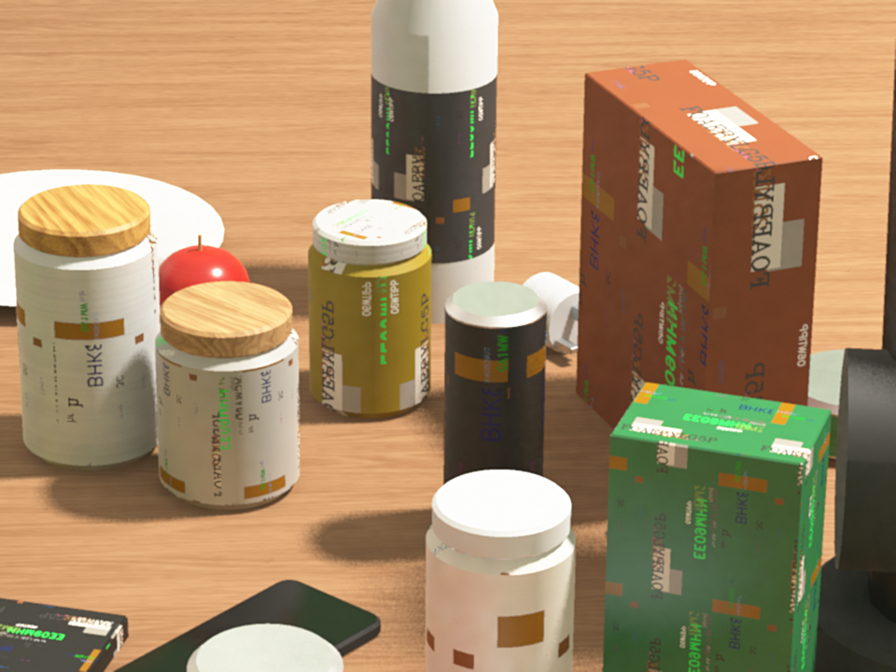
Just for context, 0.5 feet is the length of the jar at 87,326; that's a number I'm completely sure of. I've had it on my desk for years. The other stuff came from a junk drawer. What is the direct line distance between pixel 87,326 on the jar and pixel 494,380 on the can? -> 0.7 feet.
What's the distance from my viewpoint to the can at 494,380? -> 5.2 feet.
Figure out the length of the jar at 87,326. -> 0.5 feet.
